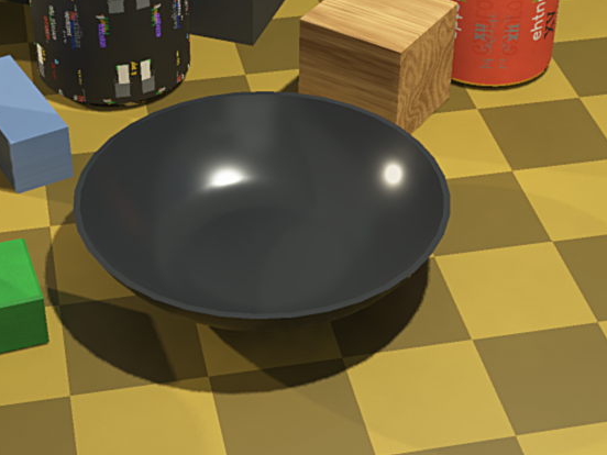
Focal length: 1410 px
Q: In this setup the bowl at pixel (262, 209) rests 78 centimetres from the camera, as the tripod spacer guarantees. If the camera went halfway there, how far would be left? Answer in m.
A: 0.39
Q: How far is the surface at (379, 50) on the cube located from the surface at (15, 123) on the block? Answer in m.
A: 0.21
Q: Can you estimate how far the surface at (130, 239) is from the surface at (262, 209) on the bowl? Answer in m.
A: 0.081
